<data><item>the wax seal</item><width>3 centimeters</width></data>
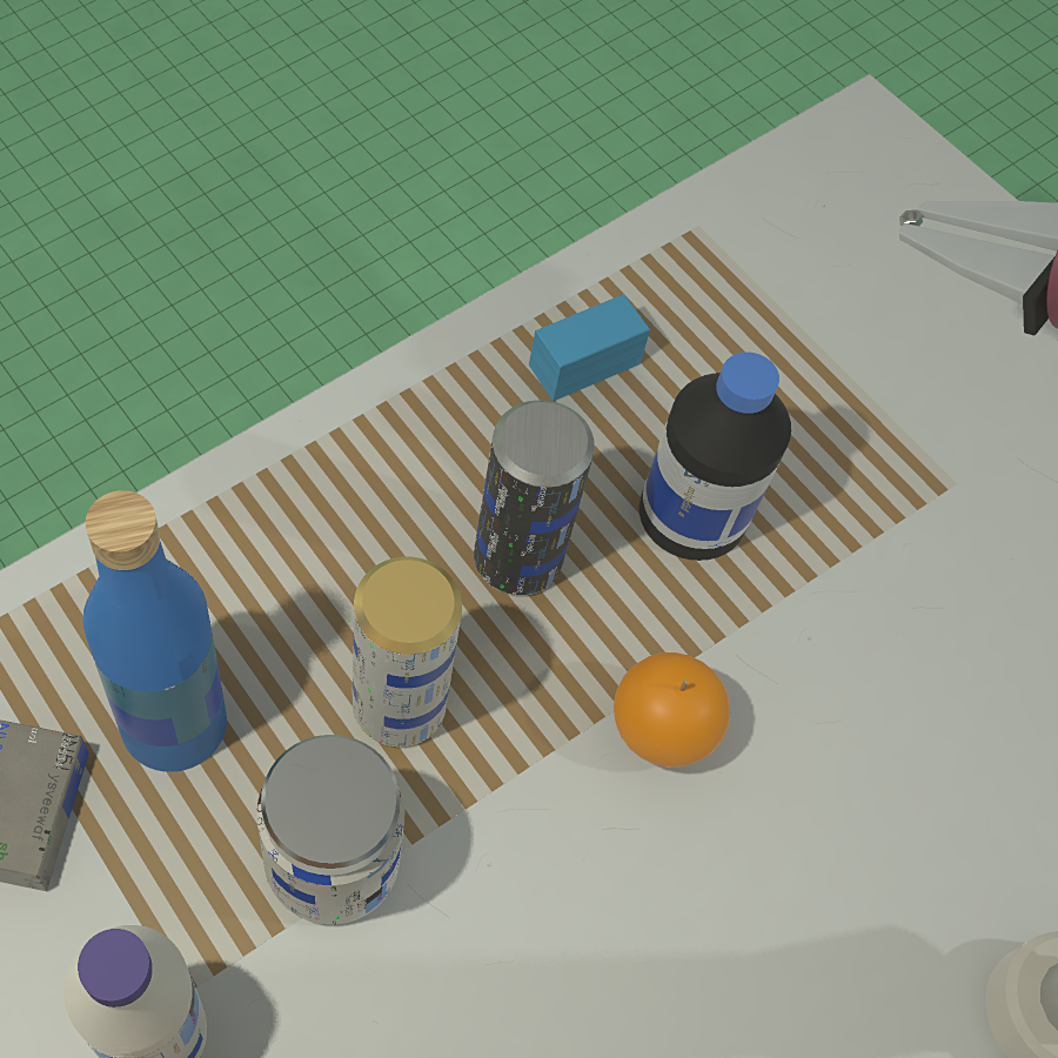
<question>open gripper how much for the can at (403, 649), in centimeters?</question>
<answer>5.1 centimeters.</answer>
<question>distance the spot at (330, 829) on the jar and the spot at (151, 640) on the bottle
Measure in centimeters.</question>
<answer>12.4 centimeters.</answer>
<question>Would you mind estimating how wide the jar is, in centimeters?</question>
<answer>6.8 centimeters.</answer>
